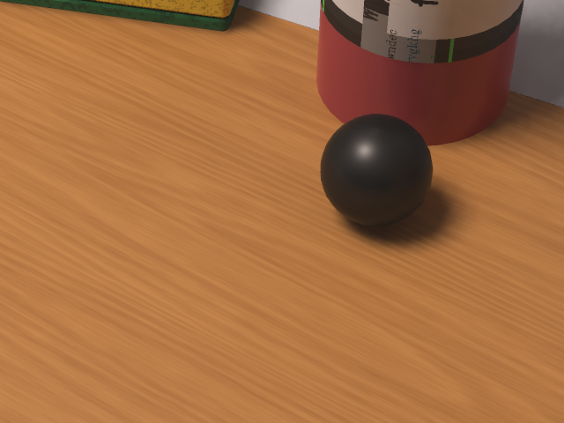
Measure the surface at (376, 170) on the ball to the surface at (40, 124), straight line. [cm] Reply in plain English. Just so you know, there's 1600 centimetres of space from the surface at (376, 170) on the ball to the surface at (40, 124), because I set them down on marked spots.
1600 centimetres can't be right. It looks like about 14.1 centimetres.
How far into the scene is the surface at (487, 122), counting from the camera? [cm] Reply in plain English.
Depth: 61.9 centimetres.
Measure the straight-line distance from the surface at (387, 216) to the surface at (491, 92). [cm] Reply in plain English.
That's roughly 7.8 centimetres.
